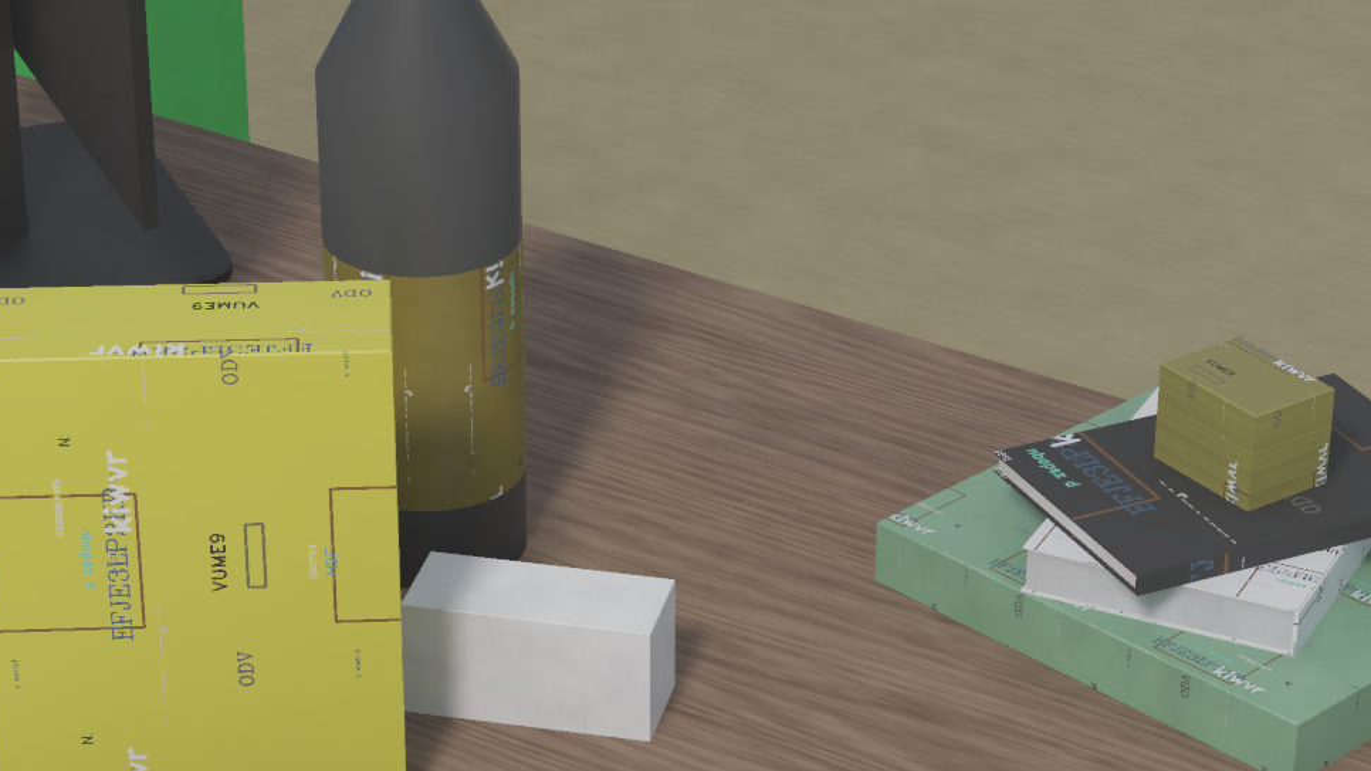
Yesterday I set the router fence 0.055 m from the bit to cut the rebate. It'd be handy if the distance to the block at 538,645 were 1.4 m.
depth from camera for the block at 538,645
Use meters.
1.8 m.
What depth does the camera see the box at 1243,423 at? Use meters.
1.8 m.
